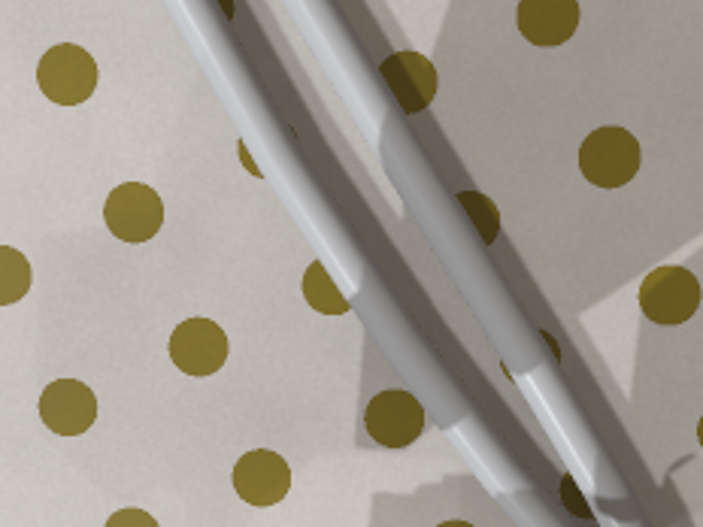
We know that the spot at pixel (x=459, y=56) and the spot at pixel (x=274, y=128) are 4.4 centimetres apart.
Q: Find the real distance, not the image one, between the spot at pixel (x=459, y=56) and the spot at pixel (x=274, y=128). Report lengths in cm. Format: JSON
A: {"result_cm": 4.4}
